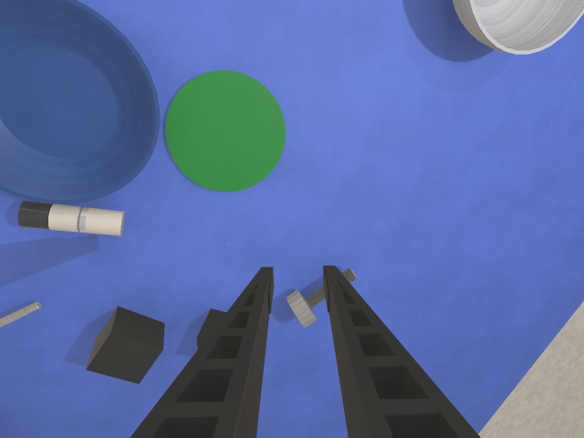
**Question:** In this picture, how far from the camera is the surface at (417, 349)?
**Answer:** Approximately 48 cm.

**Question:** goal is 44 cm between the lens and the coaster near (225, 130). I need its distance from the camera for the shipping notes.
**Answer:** Approximately 29 cm.

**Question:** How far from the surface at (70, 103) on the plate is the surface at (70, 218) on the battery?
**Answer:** Approximately 9 cm.

